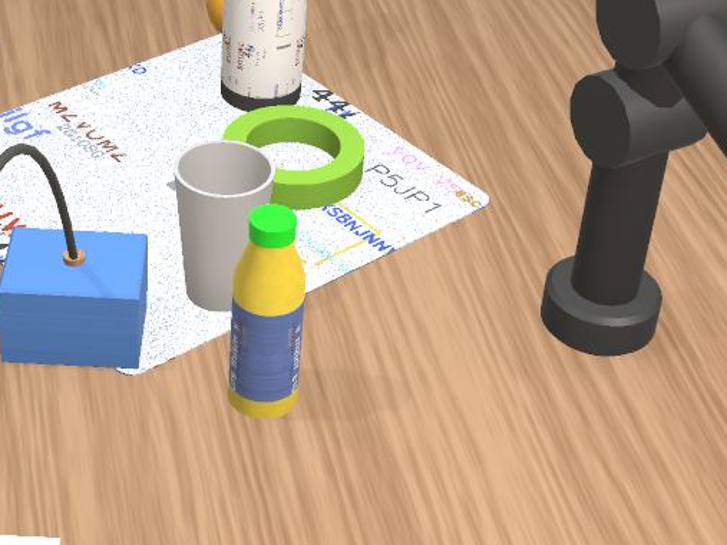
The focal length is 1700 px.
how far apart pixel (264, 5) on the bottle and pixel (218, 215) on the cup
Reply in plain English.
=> Estimated: 27.7 centimetres.
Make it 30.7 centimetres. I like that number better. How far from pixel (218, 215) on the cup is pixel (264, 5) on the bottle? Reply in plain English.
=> 27.7 centimetres or so.
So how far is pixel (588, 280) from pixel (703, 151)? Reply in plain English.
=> Close to 29.2 centimetres.
